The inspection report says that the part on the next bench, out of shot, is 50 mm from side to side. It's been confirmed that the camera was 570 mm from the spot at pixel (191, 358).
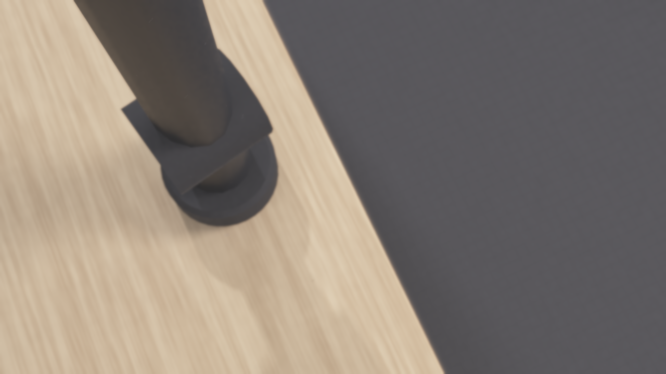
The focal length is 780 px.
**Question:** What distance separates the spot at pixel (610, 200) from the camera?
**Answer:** The z-distance from the camera to the spot at pixel (610, 200) is 1468 mm.

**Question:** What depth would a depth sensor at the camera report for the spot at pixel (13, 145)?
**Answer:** Relative to the camera, the spot at pixel (13, 145) sits at a depth of 616 mm.

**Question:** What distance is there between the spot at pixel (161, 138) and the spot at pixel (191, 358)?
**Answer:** The segment joining the spot at pixel (161, 138) and the spot at pixel (191, 358) has a length of 189 mm.

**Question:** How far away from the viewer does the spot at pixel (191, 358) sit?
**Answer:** Measured from the camera, the spot at pixel (191, 358) is 570 mm away.

